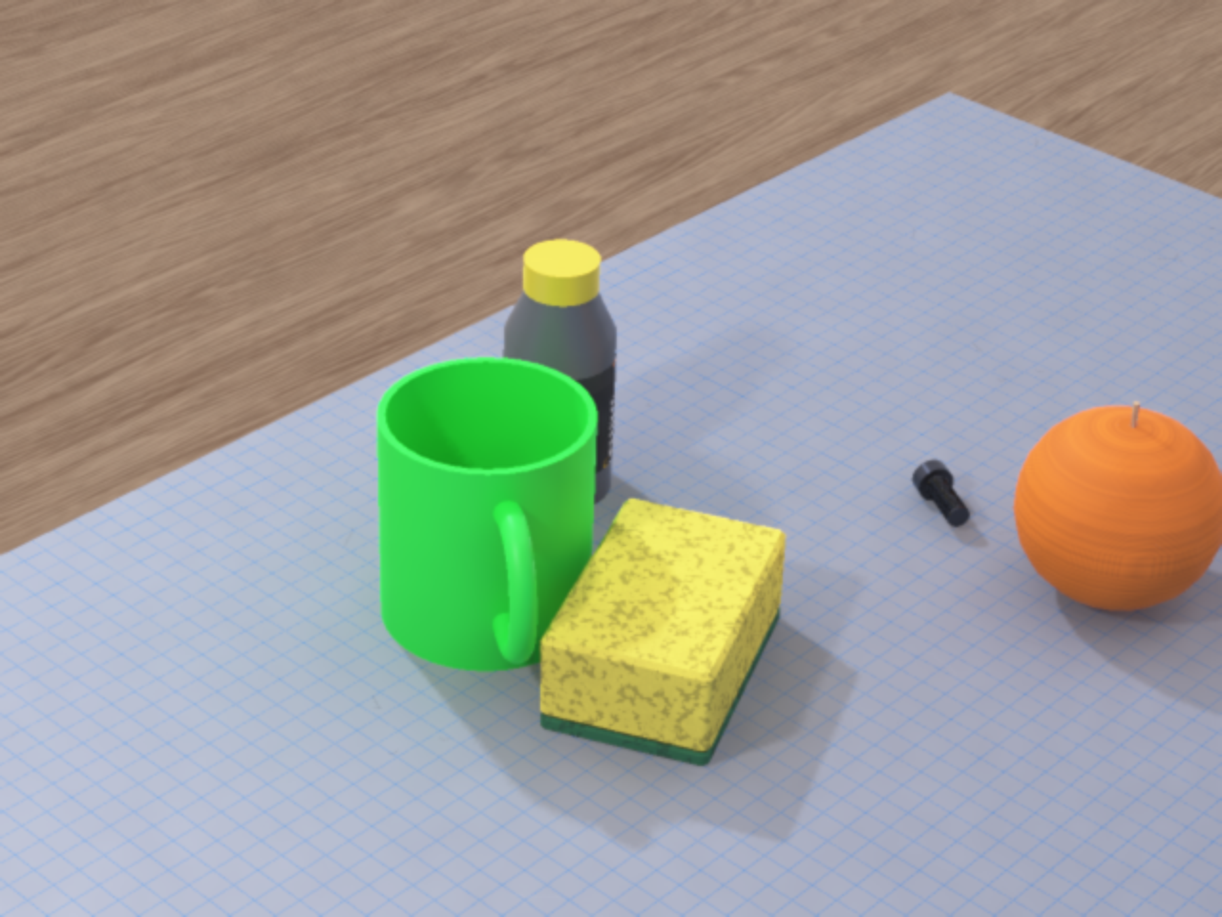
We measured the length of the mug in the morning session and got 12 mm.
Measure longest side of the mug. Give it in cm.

About 11.8 cm, going by the photo. Is 12 mm a typo?

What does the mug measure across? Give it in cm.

Roughly 7.9 cm.

